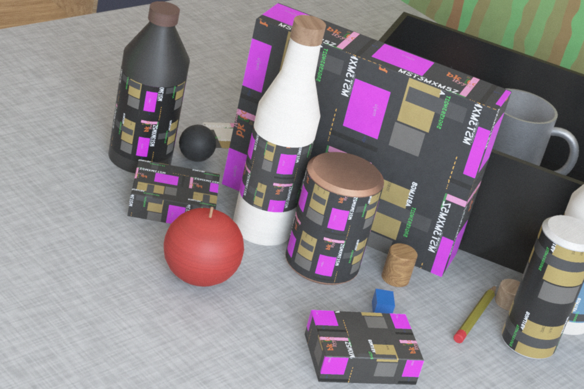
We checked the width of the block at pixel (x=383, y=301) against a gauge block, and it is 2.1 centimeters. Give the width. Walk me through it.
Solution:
True span ~ 2.1 cm (as stated)
There's nothing to calculate: the width is 2.1 cm.
